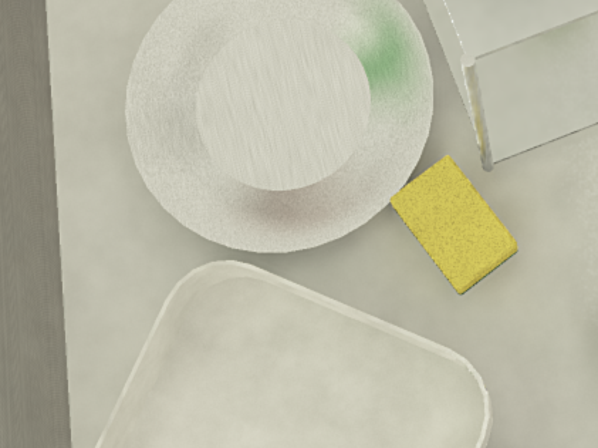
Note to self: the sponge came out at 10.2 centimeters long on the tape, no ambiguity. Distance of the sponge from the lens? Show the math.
Actual span = 10.2 cm, as given
Edges: (418, 176), (491, 272)
Apparent span = sqrt((491 - 418)^2 + (272 - 176)^2) = 121 px
Focal length ≈ 1540 px
Depth = focal length * actual span / apparent span = 1540 * 10.2 / 121 = 129.8 cm
